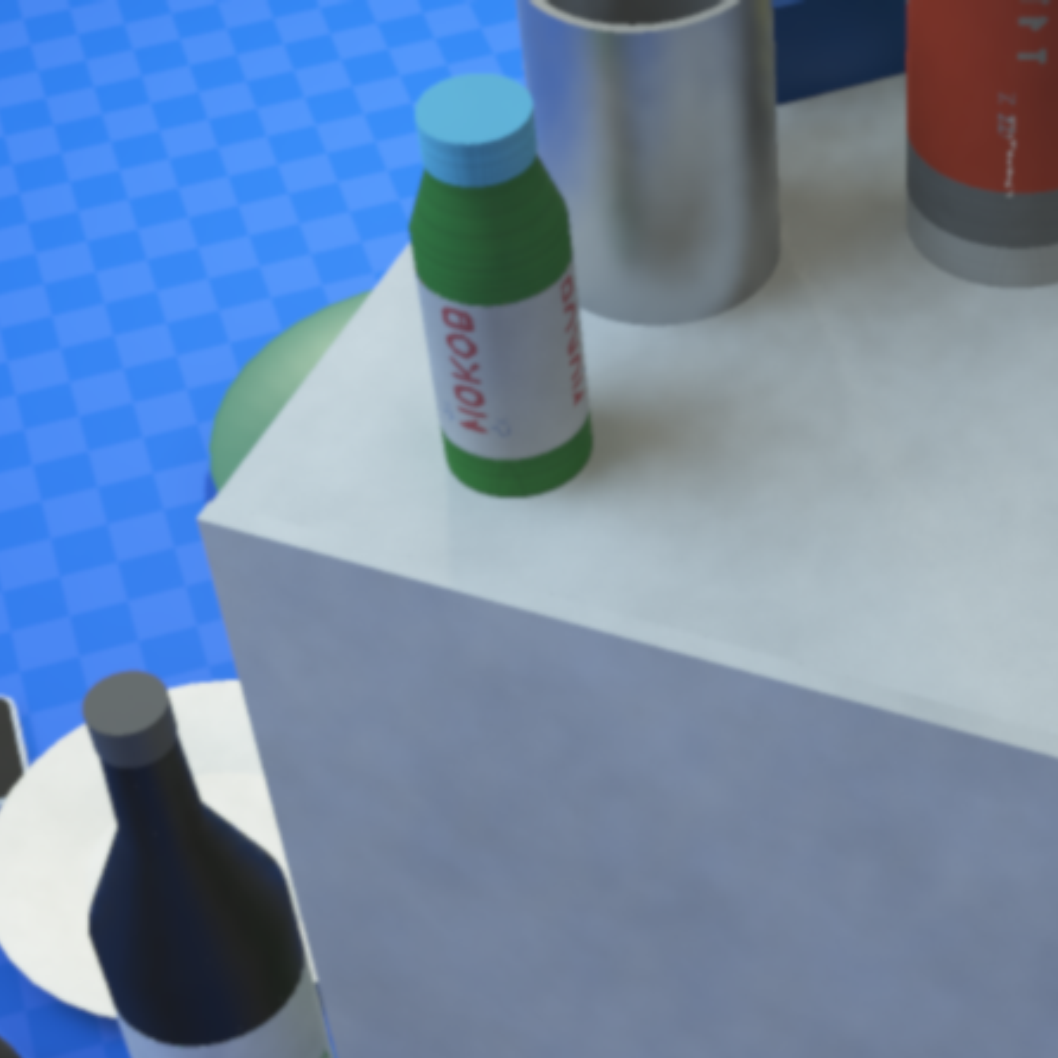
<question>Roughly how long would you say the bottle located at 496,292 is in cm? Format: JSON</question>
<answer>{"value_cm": 12.1}</answer>
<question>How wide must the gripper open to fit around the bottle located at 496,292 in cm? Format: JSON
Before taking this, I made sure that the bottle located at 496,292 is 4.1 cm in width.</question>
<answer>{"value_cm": 4.1}</answer>
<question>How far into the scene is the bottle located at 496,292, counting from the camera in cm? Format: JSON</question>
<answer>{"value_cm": 71.4}</answer>
